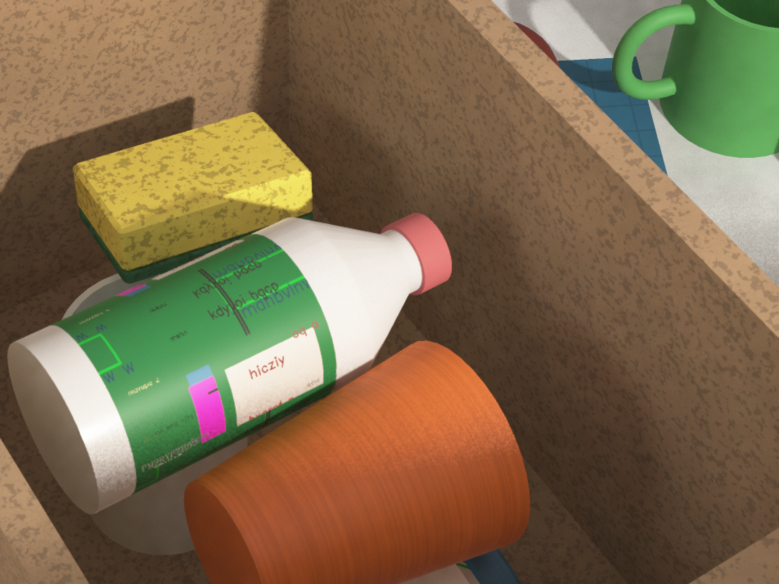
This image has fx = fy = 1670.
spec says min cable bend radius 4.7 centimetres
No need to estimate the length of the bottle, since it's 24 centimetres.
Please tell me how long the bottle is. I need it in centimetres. 24 centimetres
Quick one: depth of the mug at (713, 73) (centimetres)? 115.2 centimetres
